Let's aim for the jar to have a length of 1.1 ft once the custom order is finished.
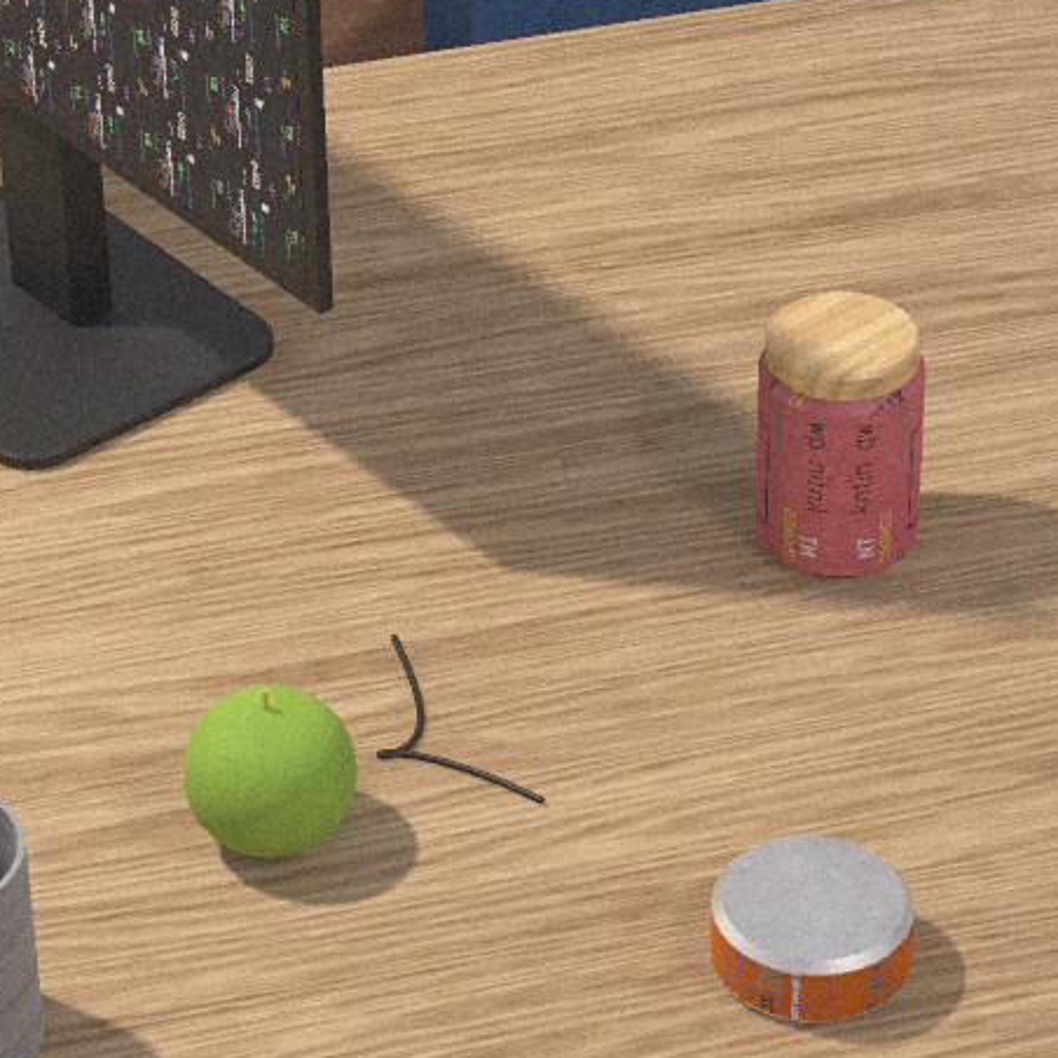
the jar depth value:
6.6 ft.
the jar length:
0.4 ft.
